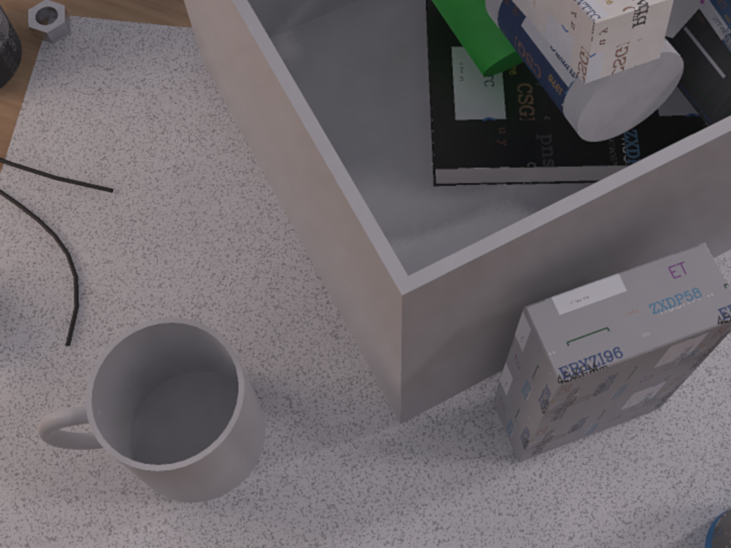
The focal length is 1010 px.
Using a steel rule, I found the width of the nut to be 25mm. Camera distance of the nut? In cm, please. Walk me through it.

Actual span ≈ 2.5 cm (as stated)
Edges: (31, 32), (66, 11)
Span in pixels = sqrt((66 - 31)^2 + (32 - 11)^2) = 41 px
Depth = focal length * actual span / span in pixels = 1010 * 2.5 / 41 = 61.6 cm
